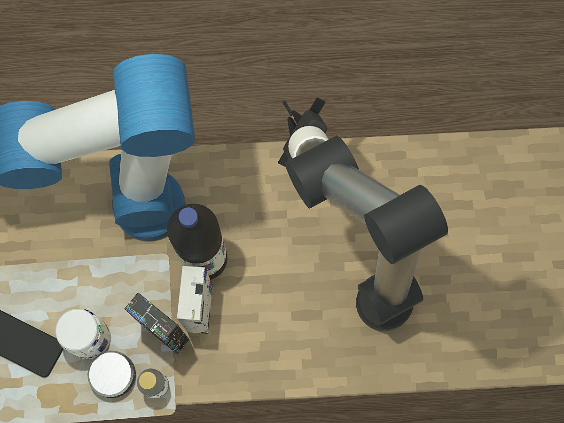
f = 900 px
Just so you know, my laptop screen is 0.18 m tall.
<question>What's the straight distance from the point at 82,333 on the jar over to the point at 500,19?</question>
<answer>About 1.77 m.</answer>
